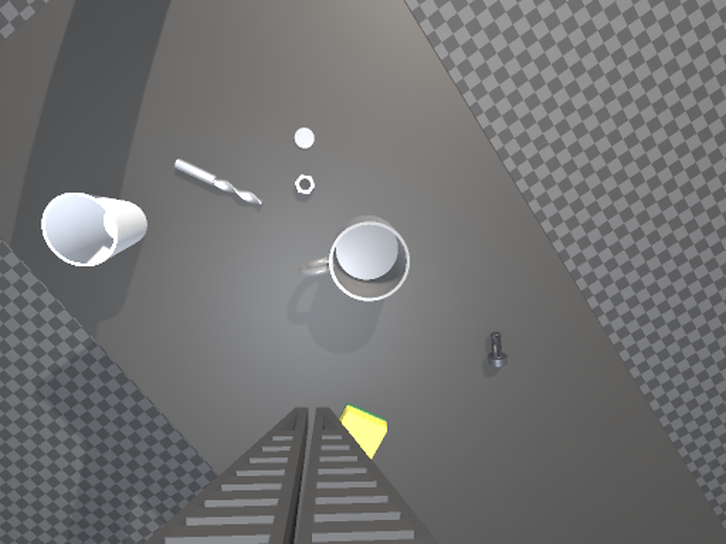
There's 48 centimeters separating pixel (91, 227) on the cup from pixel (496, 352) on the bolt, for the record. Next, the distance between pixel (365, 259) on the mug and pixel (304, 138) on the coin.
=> 15.1 centimeters.
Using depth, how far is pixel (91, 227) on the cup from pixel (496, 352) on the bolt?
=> 48 centimeters.
